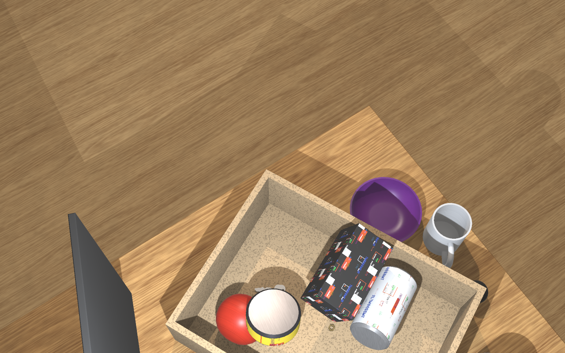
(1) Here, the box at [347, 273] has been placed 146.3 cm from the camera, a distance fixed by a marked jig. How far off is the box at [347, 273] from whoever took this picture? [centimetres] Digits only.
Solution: 146.3
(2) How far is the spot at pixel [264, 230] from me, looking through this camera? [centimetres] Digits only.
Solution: 172.6
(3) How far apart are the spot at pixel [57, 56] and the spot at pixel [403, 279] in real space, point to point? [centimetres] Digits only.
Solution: 231.8
